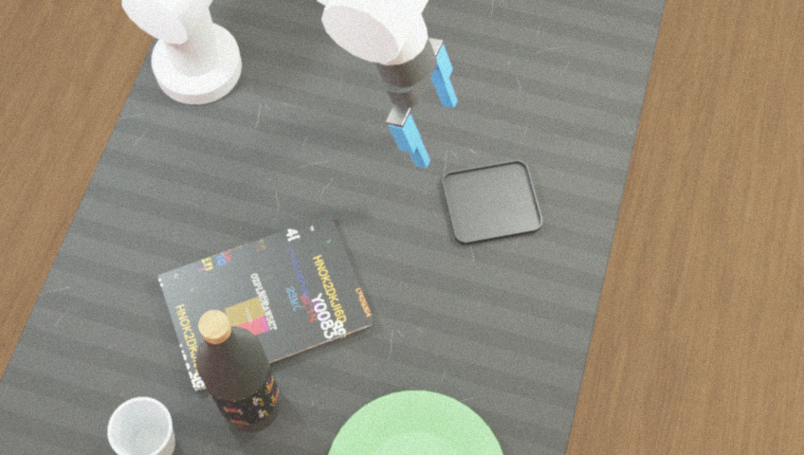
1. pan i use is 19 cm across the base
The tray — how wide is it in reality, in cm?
12.2 cm
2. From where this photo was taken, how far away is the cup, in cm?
133.2 cm
